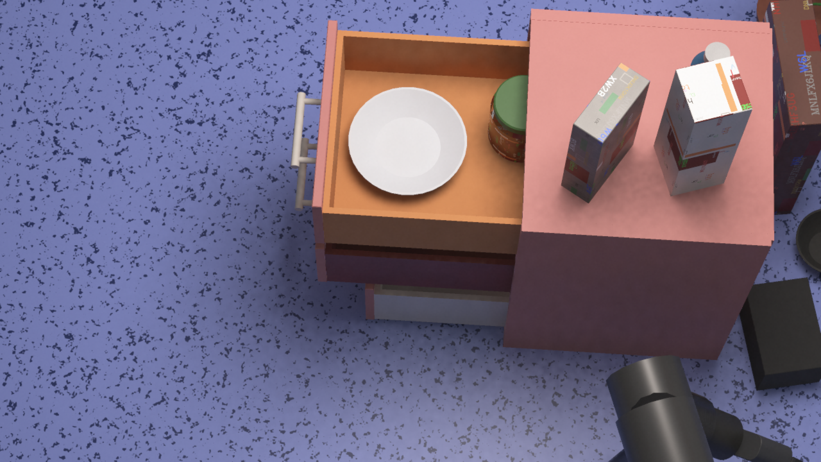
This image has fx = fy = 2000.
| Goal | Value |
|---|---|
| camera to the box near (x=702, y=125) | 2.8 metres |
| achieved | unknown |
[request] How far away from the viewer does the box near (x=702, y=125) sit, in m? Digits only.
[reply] 2.26
